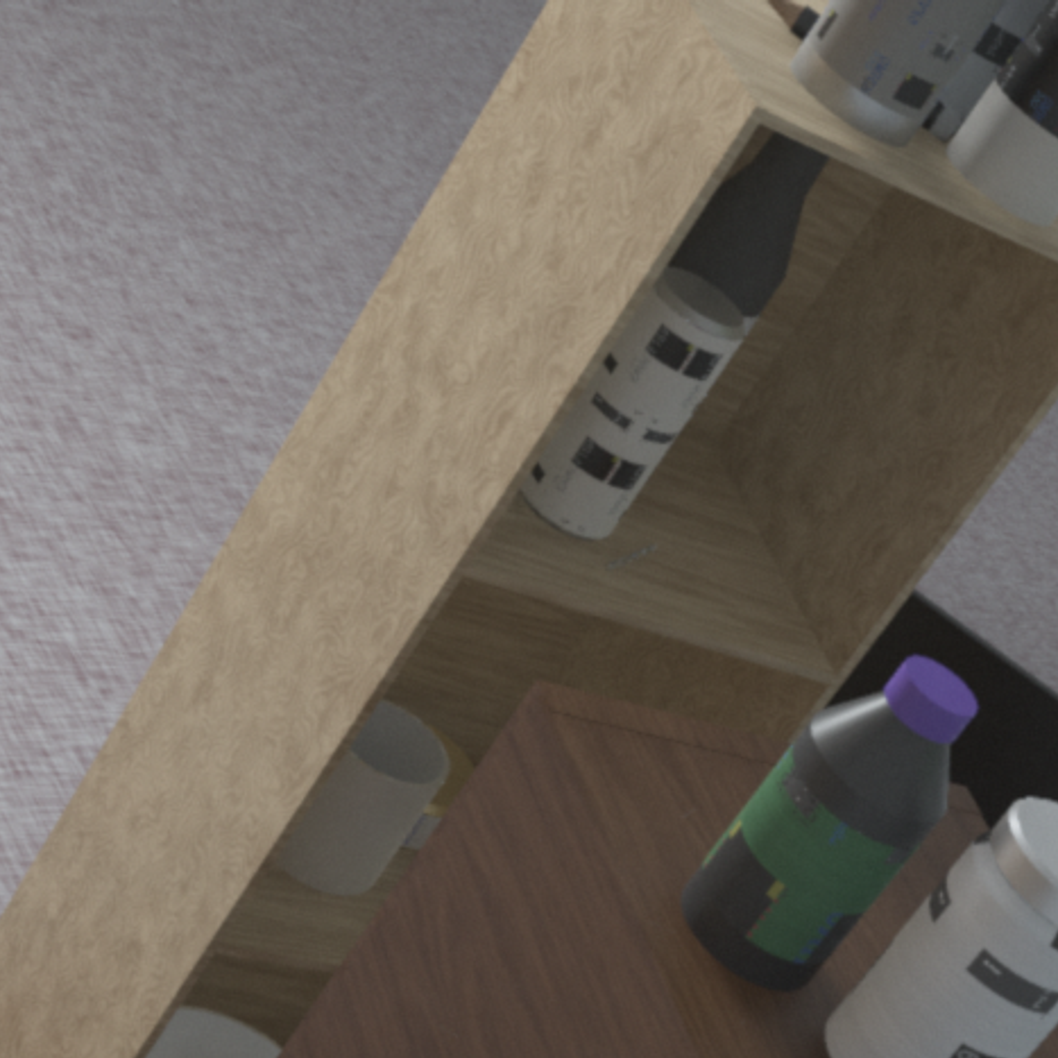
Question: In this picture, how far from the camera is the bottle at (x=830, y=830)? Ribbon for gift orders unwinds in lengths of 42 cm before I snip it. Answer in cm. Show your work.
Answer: Physical size ≈ 13.3 cm
Endpoints: (720, 963), (952, 673)
Apparent size = √((952 - 720)² + (963 - 673)²) = 371 px
Focal length ≈ 2540 px
Depth = focal length × physical size / apparent size = 2540 × 13.3 / 371 = 91.1 cm
